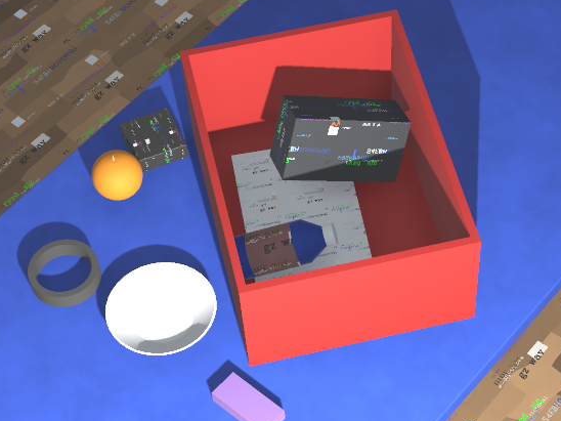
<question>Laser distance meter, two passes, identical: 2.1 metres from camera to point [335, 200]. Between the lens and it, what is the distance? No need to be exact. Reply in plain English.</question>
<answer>2.1 metres.</answer>
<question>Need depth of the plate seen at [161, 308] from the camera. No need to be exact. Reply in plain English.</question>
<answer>2 metres.</answer>
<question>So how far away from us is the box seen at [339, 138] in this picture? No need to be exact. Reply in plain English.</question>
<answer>The camera is 2 metres from the box seen at [339, 138].</answer>
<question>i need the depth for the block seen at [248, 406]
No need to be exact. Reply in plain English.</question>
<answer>The depth is 1.9 metres.</answer>
